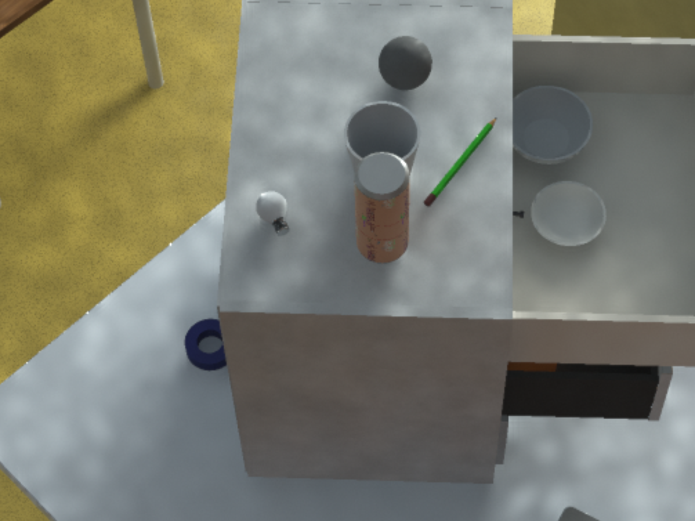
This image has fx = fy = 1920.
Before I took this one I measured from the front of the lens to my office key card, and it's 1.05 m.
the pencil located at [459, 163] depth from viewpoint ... 1.98 m
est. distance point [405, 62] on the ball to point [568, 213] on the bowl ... 0.27 m
